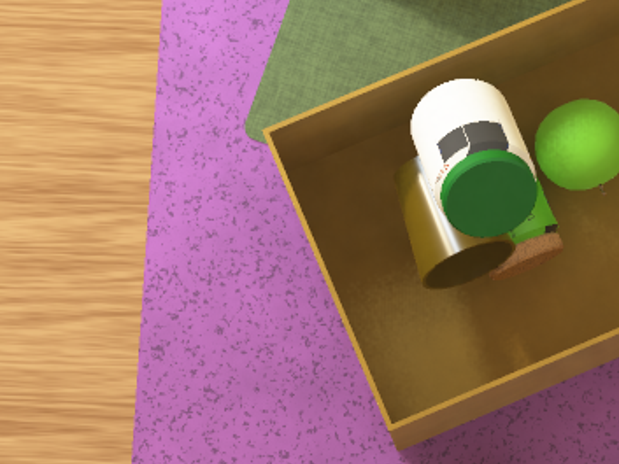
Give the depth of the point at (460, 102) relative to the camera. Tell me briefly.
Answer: Around 2.12 m.
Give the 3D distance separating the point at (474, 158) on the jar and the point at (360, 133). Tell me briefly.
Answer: The distance is about 0.23 m.
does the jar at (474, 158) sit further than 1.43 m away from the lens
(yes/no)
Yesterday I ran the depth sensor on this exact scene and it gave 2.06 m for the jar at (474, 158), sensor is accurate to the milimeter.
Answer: Yes.
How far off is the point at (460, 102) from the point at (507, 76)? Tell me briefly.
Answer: 0.18 m
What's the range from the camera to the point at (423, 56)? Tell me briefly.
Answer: The camera is 2.32 m from the point at (423, 56).
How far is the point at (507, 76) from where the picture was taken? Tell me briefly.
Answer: Depth: 2.29 m.
